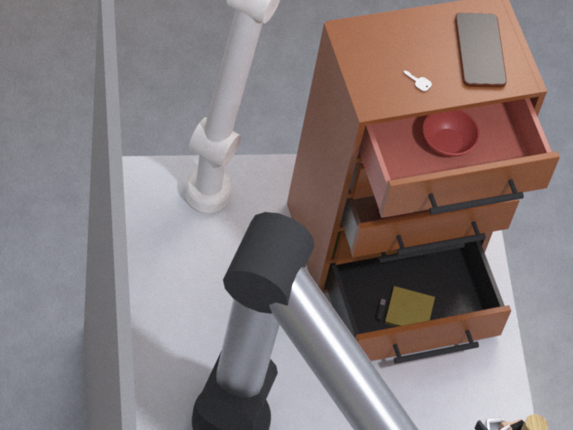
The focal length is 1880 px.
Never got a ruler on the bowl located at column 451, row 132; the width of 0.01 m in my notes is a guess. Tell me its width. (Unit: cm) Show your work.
Distance from the camera ≈ 303.8 cm
Opposite edges: (425, 138), (478, 129)
Apparent span = √((478 - 425)² + (138 - 129)²) = 54 px
True span = distance from the camera · apparent span / focal length = 303.8 · 54 / 1880 = 8.7 cm
